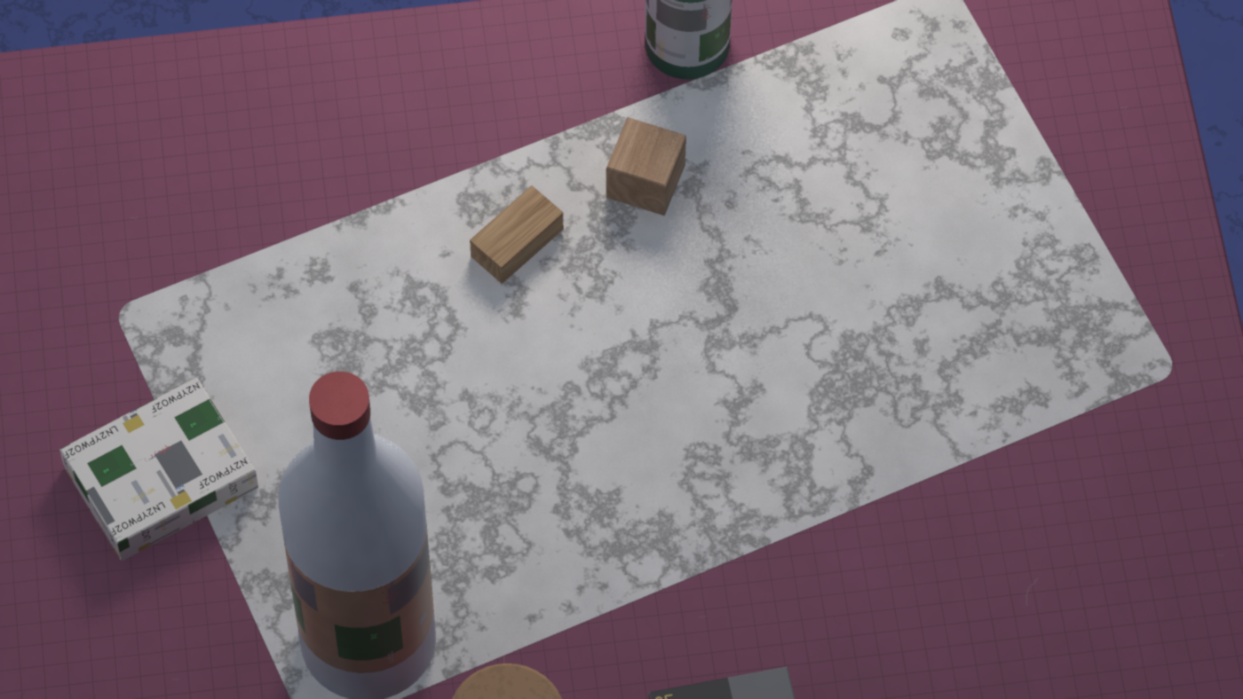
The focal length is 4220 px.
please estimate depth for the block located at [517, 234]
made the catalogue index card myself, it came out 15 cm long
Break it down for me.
Actual size ≈ 5.5 cm
Endpoints: (481, 265), (551, 203)
Size in pixels = √((551 - 481)² + (265 - 203)²) = 94 px
Distance = focal length · actual size / size in pixels = 4220 · 5.5 / 94 = 246.9 cm
